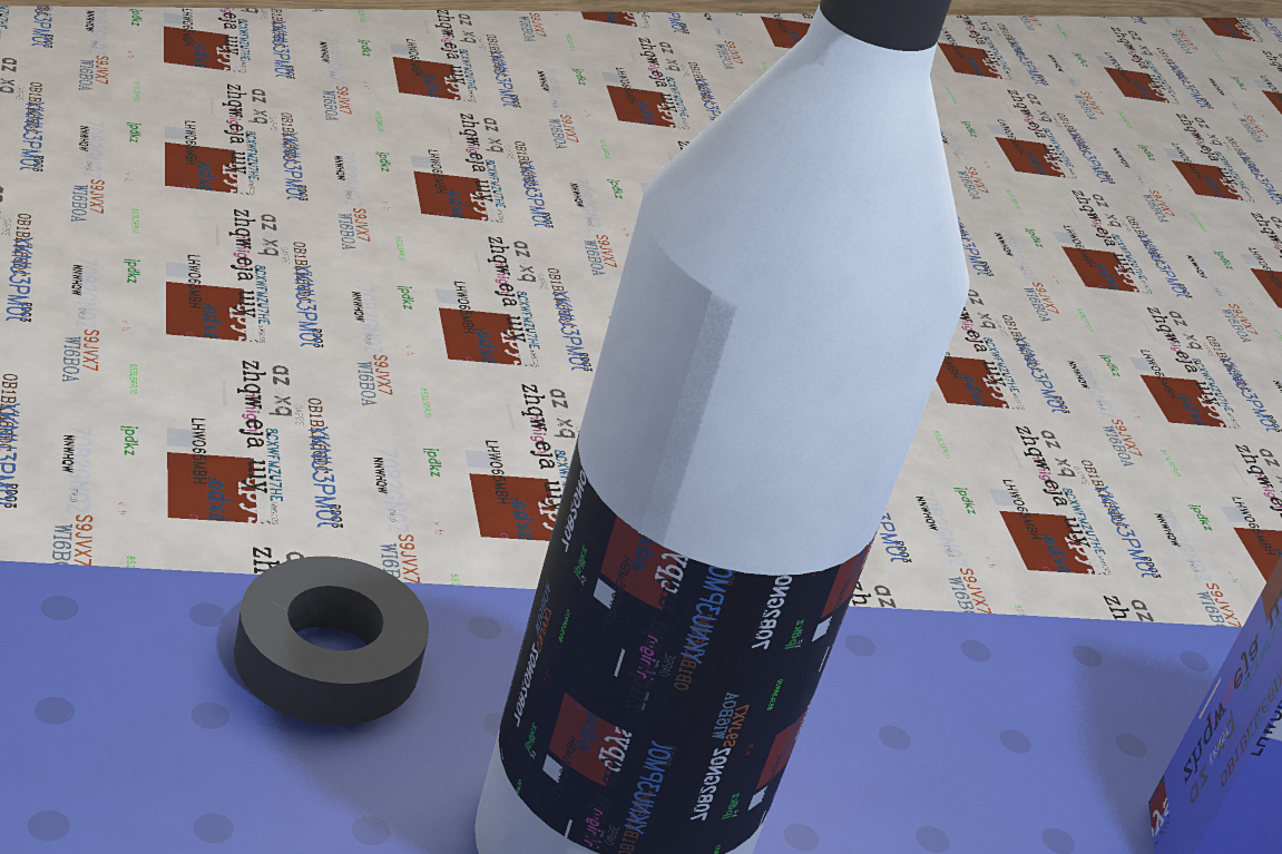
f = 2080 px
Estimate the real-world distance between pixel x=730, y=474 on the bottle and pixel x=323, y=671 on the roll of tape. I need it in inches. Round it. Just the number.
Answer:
8
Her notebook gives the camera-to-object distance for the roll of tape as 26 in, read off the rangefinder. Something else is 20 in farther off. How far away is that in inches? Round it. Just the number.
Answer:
46
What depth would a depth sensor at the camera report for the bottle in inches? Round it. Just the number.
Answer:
20
